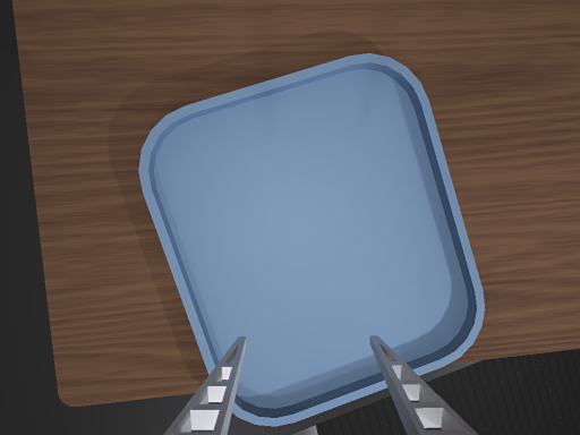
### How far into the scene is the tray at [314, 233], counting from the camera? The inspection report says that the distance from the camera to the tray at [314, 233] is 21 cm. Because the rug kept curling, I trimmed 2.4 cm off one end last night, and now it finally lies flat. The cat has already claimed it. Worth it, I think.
21 cm

